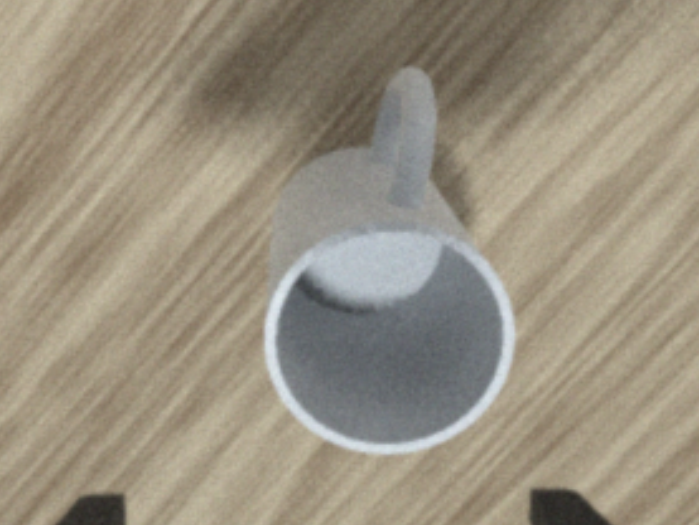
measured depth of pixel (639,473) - 38.6 cm.
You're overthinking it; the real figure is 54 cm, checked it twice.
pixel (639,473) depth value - 54 cm.
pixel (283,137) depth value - 46.2 cm.
